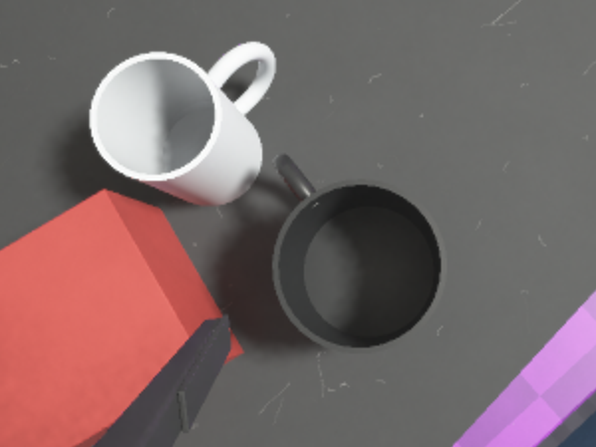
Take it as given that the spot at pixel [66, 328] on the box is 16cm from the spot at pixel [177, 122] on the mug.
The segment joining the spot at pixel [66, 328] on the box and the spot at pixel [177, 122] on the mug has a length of 16cm.
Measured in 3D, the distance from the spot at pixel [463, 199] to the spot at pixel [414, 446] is 16.1cm.
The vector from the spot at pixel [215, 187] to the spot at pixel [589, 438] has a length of 93cm.
